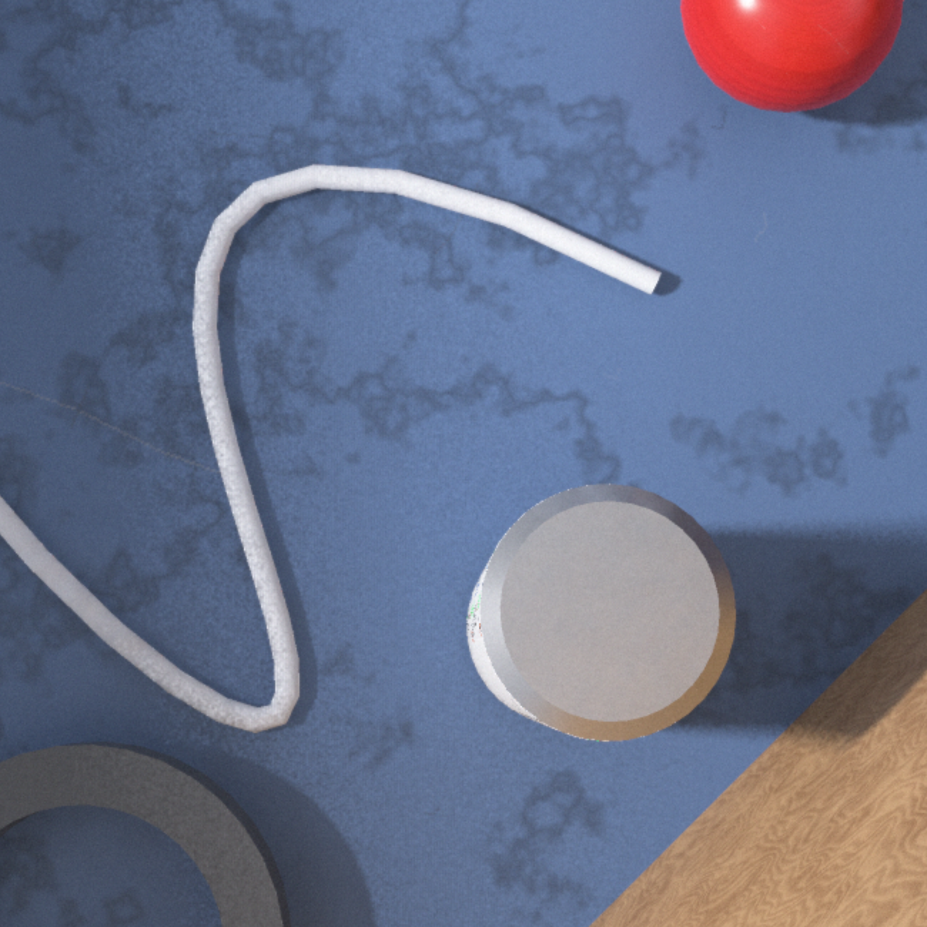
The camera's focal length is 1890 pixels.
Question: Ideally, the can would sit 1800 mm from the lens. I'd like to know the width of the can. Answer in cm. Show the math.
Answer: Depth ≈ 39.0 cm
Endpoints: (492, 556), (720, 670)
Size in the image = √((720 − 492)² + (670 − 556)²) = 255 px
Actual size = depth × size in the image / focal length = 39.0 × 255 / 1890 = 5.3 cm
